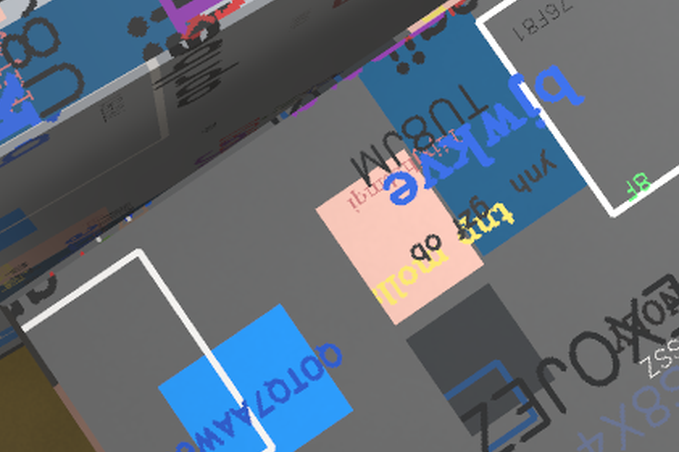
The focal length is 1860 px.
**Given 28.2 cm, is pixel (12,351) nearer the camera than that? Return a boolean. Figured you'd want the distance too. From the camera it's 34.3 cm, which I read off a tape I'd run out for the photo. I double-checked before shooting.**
false

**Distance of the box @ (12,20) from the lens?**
17.3 cm

